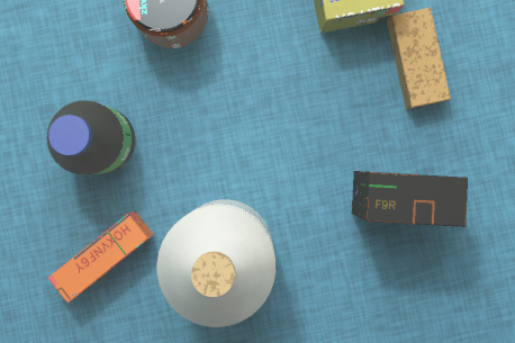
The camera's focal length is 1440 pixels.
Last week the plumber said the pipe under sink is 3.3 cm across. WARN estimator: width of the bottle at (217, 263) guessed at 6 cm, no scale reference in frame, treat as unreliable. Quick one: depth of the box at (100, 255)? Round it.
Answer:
122 cm
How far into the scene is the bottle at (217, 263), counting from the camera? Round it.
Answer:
99 cm
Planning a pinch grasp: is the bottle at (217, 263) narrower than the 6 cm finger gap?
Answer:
no
